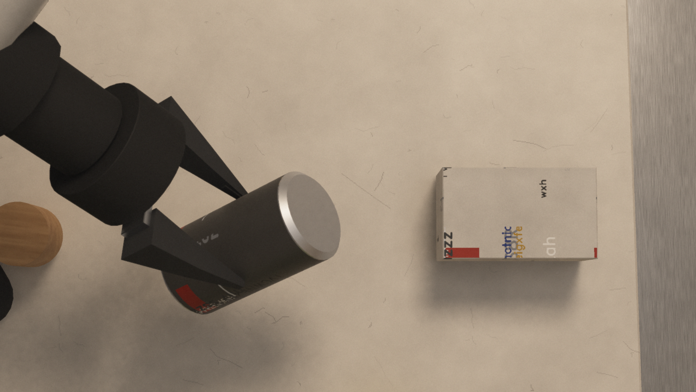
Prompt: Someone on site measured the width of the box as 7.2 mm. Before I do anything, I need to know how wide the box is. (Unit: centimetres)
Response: That 7.2 mm doesn't fit this picture. I'd estimate 7.2 cm.

